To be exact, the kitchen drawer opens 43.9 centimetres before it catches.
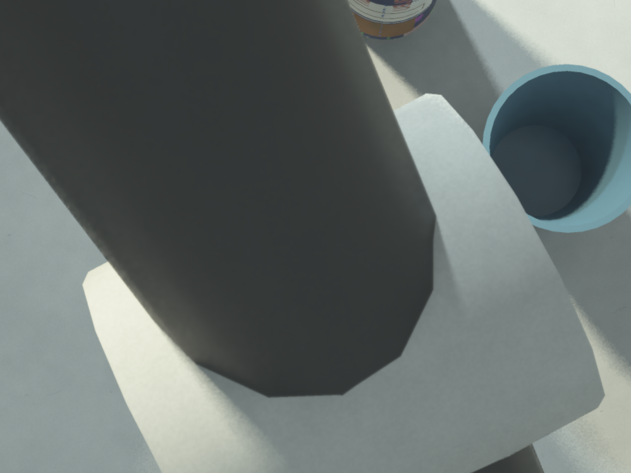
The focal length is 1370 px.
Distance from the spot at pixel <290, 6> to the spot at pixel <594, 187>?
47.1 centimetres

